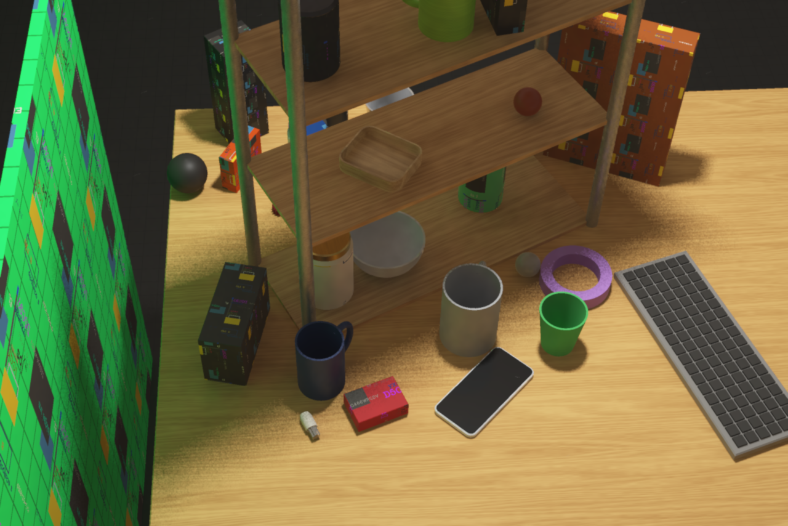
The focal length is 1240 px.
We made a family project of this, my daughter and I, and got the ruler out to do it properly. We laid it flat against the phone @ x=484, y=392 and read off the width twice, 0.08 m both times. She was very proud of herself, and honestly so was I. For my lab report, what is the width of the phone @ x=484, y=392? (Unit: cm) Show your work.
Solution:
Real size ≈ 8.0 cm (from the question)
Answer: 8.0 cm
